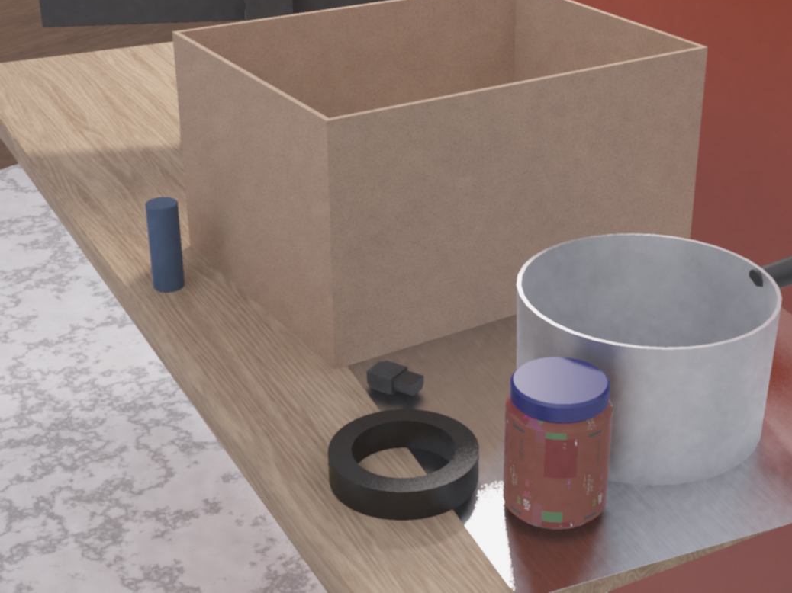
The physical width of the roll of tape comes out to 107 mm.
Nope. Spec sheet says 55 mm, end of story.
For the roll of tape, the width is 55 mm.
